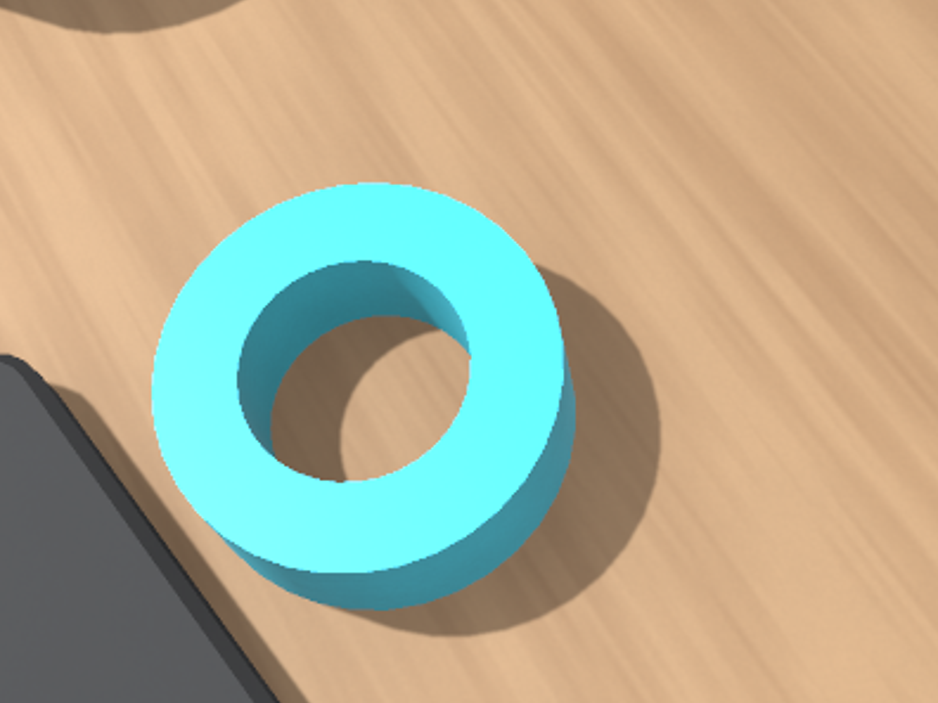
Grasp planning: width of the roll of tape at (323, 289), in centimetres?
5.9 centimeters
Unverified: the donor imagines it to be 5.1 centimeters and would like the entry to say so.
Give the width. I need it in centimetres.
5.9 centimeters
